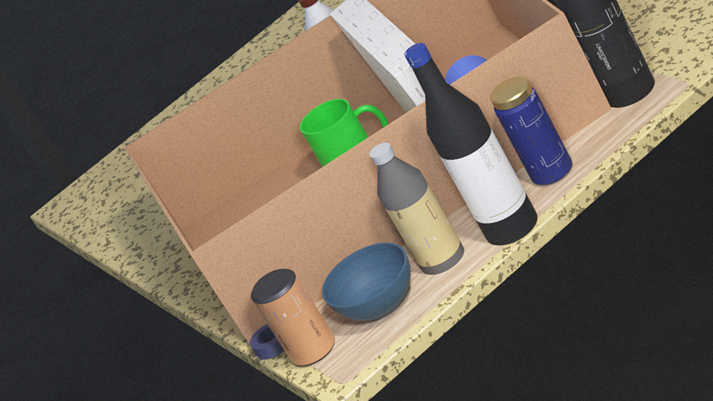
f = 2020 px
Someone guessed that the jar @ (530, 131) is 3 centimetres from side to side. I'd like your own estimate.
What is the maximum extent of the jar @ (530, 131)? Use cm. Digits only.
16
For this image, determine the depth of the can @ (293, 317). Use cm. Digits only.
262
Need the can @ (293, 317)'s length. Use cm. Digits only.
13
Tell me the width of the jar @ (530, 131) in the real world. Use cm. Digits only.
6
